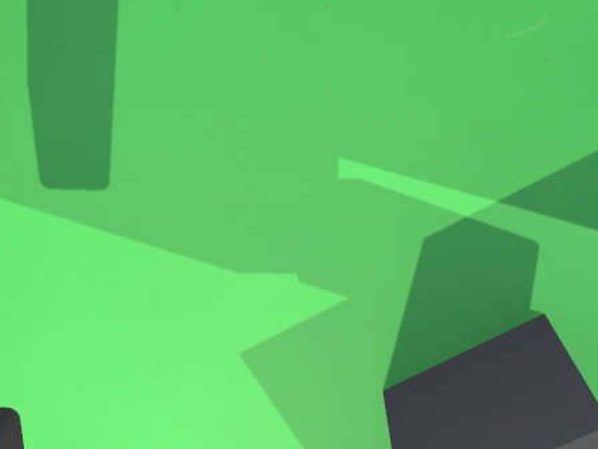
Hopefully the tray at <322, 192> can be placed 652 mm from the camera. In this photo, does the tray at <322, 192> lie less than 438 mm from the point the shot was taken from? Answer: yes
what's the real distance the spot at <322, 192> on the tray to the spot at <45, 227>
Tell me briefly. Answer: 40 mm or so.
